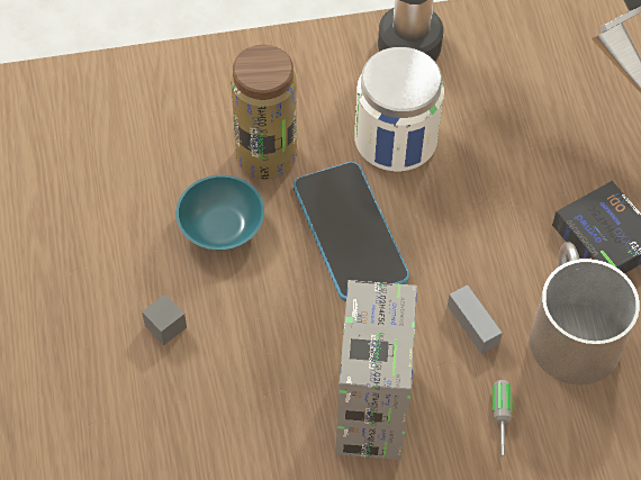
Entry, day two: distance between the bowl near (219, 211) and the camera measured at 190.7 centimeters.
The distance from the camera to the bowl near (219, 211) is 190.7 centimeters.
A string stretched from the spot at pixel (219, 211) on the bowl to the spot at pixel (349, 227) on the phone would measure 17.5 centimeters.
